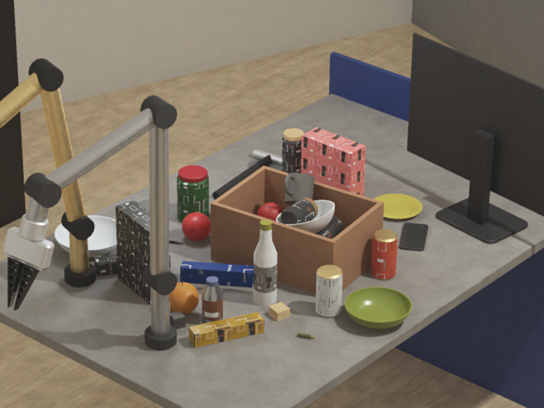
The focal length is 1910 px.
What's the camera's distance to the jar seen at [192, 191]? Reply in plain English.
In camera coordinates, the jar seen at [192, 191] has a depth of 5.24m.
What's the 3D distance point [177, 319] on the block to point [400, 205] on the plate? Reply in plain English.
The straight-line distance between point [177, 319] on the block and point [400, 205] on the plate is 0.89m.
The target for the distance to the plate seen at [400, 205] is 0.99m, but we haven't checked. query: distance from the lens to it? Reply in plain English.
The distance from the camera to the plate seen at [400, 205] is 5.4m.
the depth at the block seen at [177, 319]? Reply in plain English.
The range from the camera to the block seen at [177, 319] is 4.8m.
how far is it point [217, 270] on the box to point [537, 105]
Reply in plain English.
Measured in 3D, the distance from point [217, 270] on the box to point [537, 105] is 0.95m.
